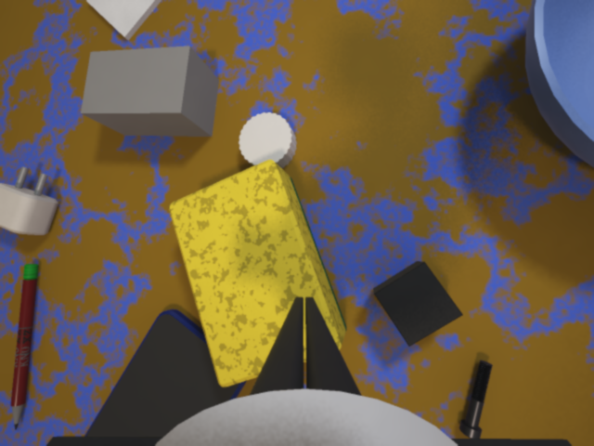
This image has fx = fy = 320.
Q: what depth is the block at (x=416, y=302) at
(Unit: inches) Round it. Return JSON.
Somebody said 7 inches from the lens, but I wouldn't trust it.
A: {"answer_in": 6}
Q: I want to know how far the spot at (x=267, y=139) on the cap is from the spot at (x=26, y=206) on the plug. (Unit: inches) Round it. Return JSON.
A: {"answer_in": 7}
